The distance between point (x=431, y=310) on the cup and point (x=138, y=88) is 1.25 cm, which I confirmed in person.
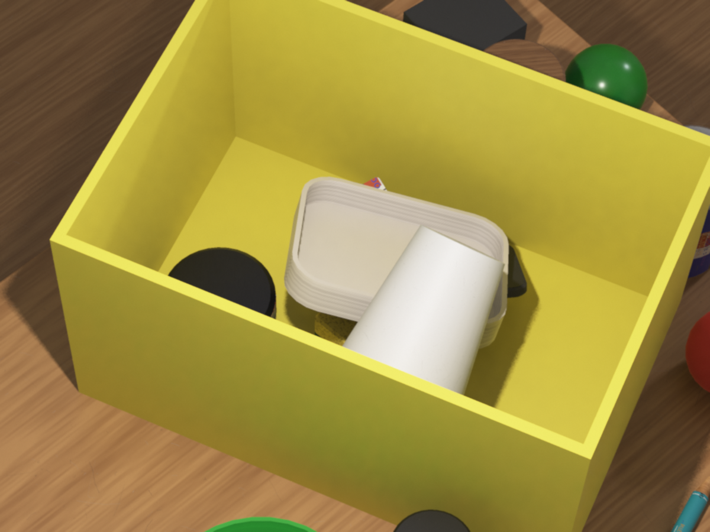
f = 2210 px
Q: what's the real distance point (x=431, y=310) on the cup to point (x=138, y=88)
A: That 1.25 cm doesn't fit this picture. I'd estimate 1.25 m.
